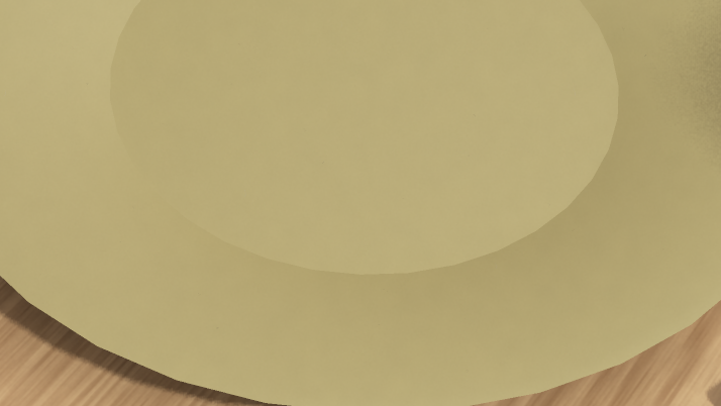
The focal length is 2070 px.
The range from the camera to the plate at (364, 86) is 0.43 meters.
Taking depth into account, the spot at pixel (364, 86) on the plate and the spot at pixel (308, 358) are 0.08 meters apart.
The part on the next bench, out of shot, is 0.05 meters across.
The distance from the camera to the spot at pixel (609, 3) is 0.45 meters.
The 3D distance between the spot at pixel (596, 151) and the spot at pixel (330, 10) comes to 0.07 meters.
